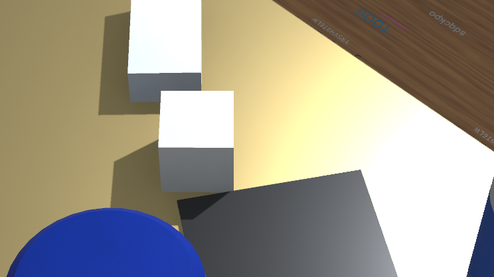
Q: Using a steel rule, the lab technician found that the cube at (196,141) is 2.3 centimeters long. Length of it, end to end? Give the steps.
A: True size = 2.3 cm (your figure)
No estimate is needed, so the answer is 2.3 cm.
